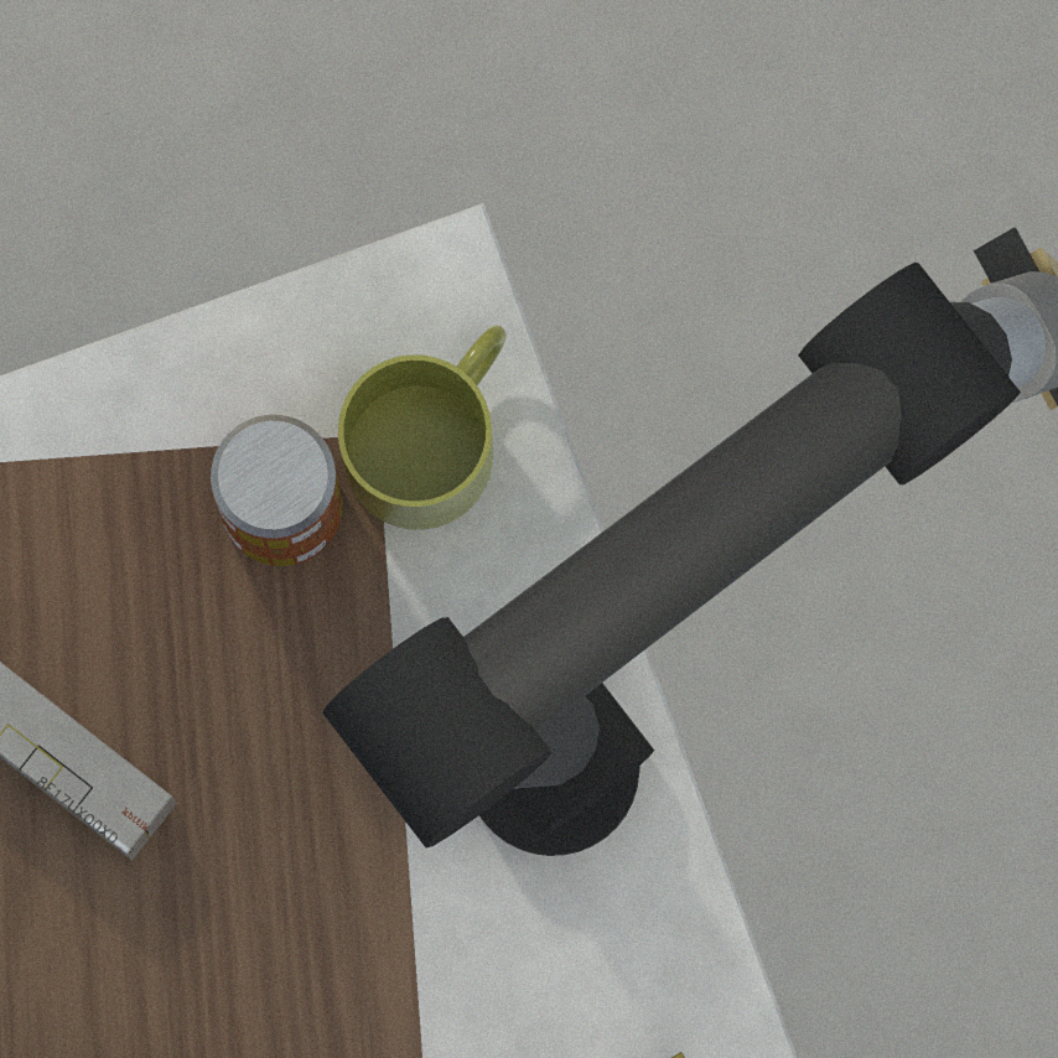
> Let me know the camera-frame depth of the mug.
3.53 meters
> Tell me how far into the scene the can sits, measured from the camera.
3.41 meters
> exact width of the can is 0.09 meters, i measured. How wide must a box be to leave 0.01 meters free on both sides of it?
0.11 meters
